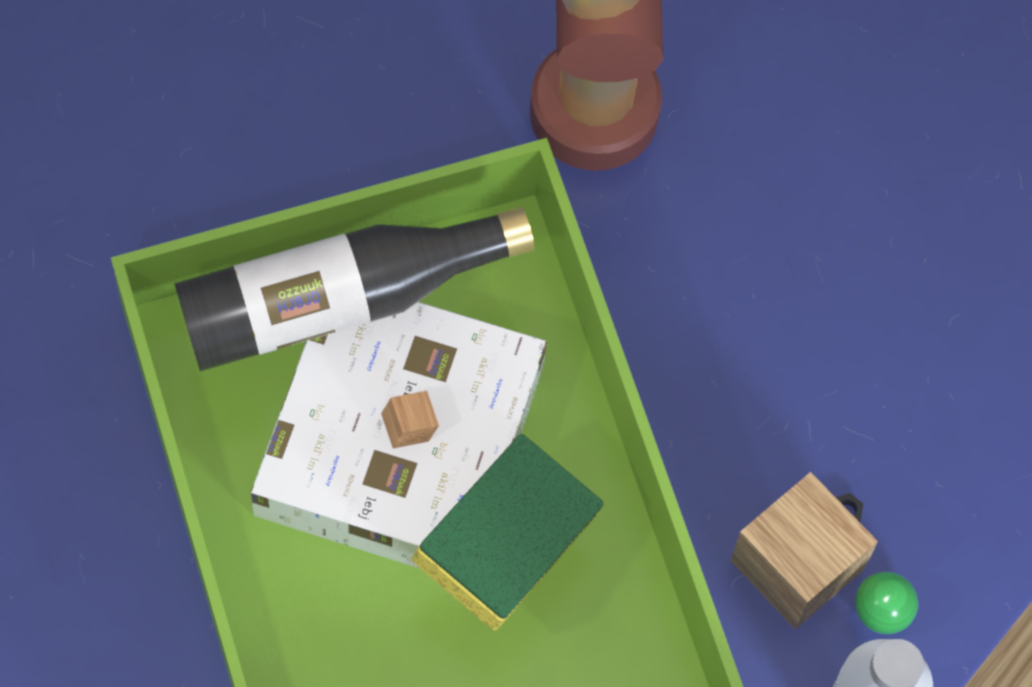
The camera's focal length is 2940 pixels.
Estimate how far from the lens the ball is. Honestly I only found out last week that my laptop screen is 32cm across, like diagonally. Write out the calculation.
Actual size ≈ 3.9 cm
Edges: (864, 624), (908, 581)
Size in the image = √((908 − 864)² + (624 − 581)²) = 62 px
Depth = focal length × actual size / size in the image = 2940 × 3.9 / 62 = 184.9 cm
